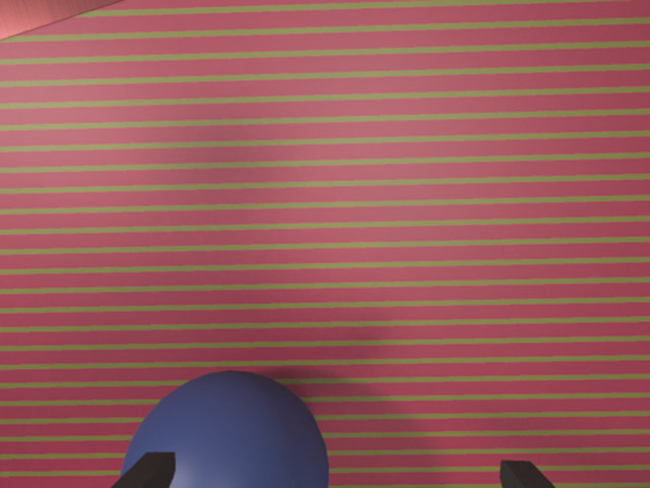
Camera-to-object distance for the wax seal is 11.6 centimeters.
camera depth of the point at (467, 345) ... 20.2 centimeters
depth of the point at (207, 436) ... 14.5 centimeters
